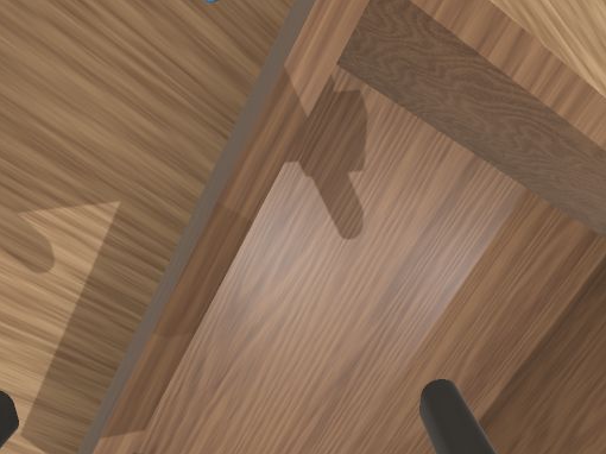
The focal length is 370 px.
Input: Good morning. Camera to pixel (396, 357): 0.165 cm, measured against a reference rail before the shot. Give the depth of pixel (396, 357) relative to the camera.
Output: About 0.165 meters, going by the photo. Is 0.165 cm a typo?
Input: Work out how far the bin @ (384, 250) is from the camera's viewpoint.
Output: 0.146 meters
